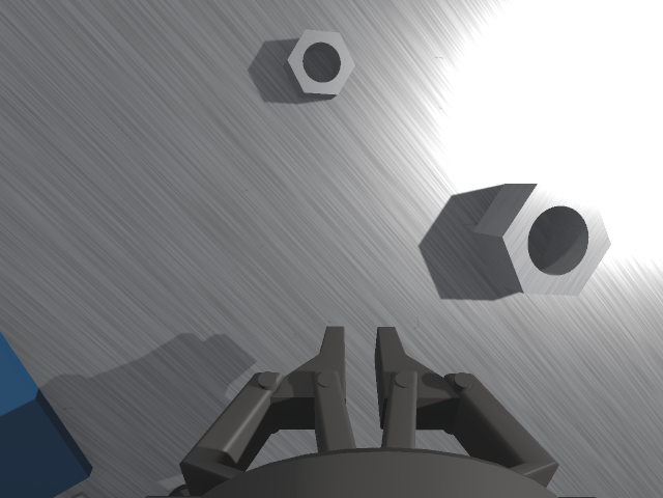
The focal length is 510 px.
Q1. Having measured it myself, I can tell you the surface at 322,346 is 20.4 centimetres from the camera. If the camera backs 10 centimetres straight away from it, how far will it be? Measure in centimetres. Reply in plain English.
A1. That would be 30.4 centimetres.

